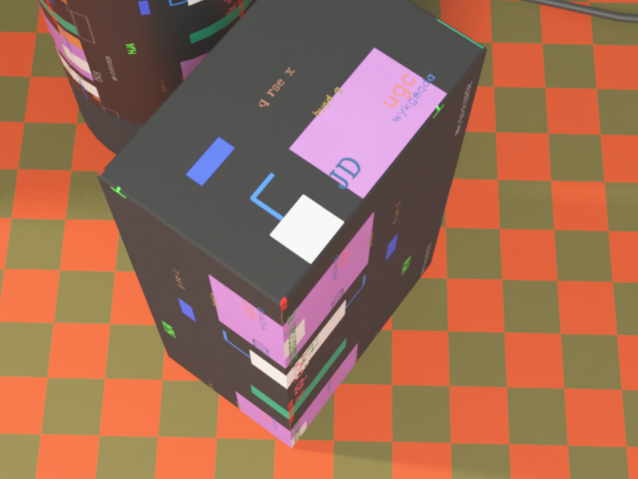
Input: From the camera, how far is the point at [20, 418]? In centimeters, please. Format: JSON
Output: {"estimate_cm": 44.5}
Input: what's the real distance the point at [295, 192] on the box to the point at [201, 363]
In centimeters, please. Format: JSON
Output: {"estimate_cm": 13.8}
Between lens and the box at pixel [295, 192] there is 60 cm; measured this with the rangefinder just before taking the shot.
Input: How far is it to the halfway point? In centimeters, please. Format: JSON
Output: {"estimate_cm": 30}
